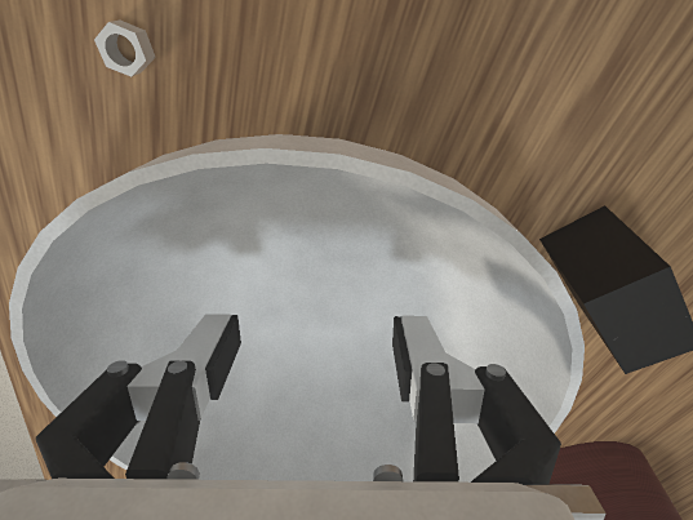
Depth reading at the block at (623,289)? ~0.121 m.
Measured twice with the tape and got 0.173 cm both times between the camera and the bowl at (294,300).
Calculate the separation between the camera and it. It looks closer to 0.173 m, so I'd double-check that 0.173 cm.
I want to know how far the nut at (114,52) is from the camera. ~0.115 m.
